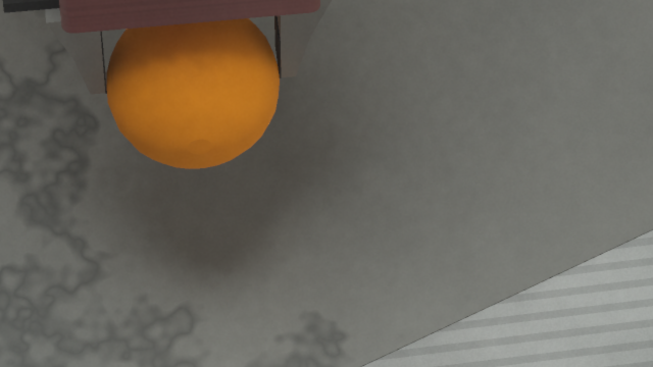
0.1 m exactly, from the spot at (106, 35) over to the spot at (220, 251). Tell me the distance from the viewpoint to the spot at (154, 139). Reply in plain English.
That's 1.2 m.
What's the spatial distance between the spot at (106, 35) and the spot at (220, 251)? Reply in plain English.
It comes to 0.1 m.
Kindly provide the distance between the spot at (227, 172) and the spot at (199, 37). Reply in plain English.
I get 0.14 m.
